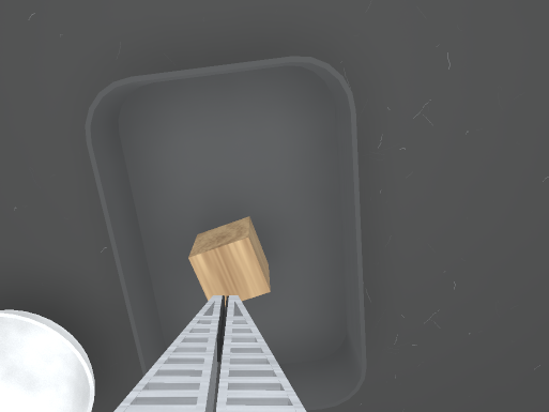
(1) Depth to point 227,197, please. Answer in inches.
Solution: Point 227,197 sits 10.6 inches from the camera.
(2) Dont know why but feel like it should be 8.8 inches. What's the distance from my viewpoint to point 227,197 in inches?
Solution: Along the camera's viewing axis, point 227,197 is 10.6 inches out.
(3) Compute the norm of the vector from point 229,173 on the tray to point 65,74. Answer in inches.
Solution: The Euclidean distance from point 229,173 on the tray to point 65,74 measures 4.8 inches.
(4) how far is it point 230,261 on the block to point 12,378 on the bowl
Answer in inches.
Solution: The direct distance between point 230,261 on the block and point 12,378 on the bowl works out to 8.6 inches.
